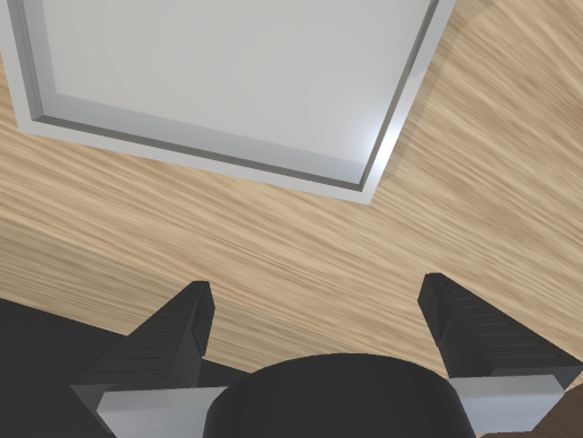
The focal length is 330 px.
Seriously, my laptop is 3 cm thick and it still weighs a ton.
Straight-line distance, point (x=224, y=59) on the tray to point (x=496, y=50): 13.5 cm.
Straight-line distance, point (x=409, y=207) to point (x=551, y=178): 8.8 cm.
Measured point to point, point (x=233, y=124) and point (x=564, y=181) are 20.5 cm apart.
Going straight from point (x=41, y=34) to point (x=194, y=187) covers 9.9 cm.
